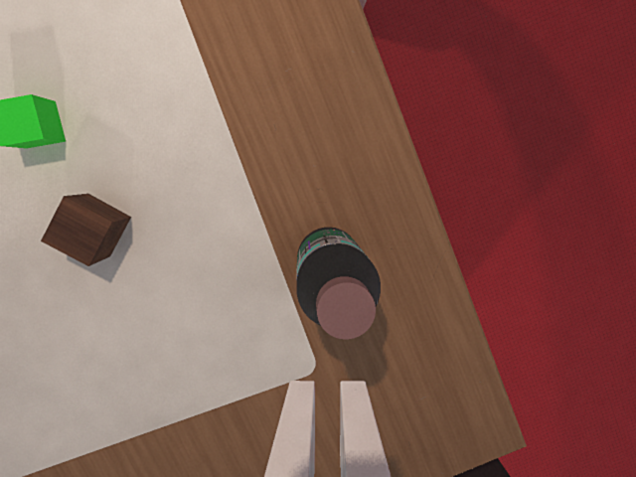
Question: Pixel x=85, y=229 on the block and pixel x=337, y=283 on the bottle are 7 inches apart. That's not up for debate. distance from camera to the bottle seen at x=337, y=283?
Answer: 8 inches

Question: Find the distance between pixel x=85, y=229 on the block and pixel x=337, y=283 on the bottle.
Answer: 7 inches

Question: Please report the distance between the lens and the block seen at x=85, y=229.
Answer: 11 inches

